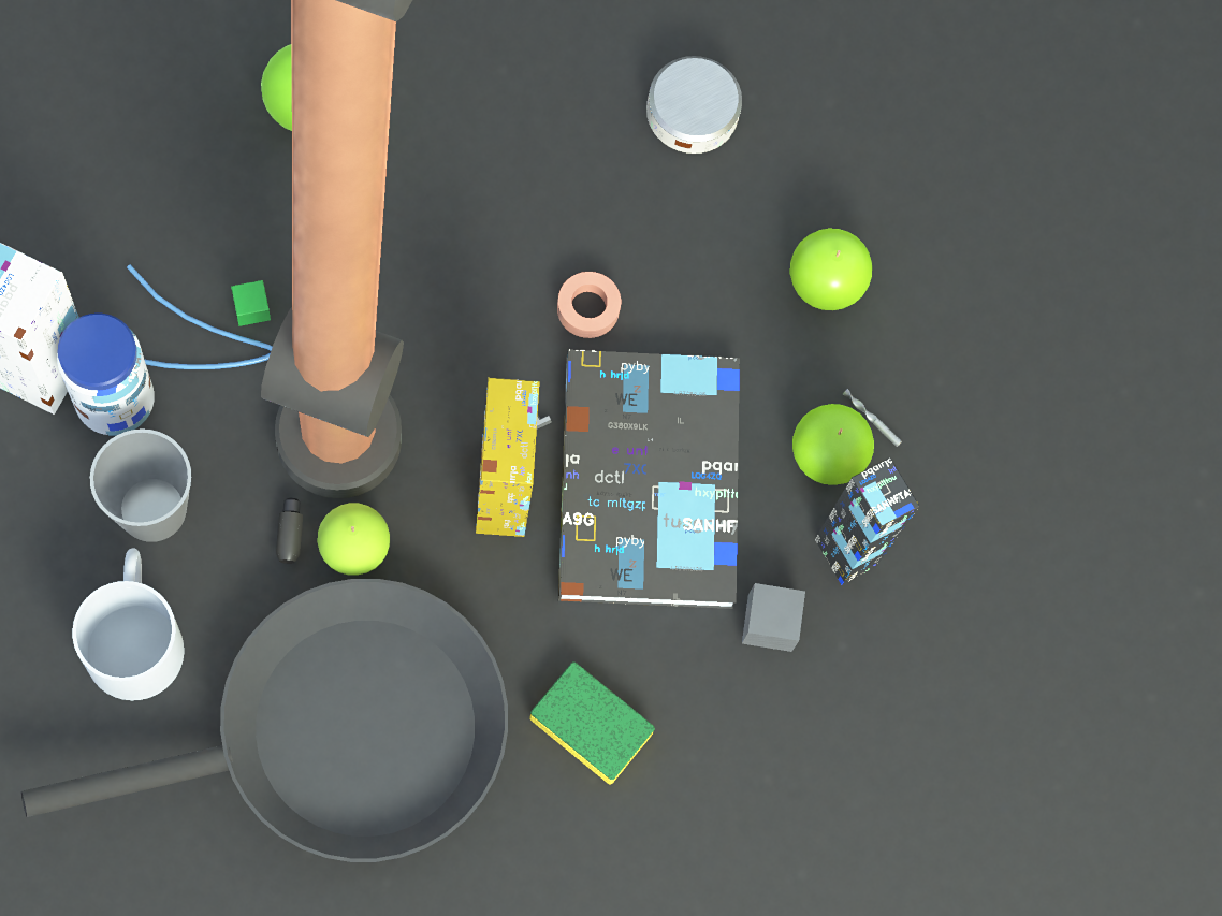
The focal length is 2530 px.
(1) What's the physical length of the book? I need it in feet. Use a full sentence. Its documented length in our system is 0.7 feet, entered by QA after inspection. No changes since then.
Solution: The longest visible dimension of the book is 0.7 feet.
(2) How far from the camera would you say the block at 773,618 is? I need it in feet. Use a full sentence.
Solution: Along the camera's viewing axis, the block at 773,618 is 6.7 feet out.
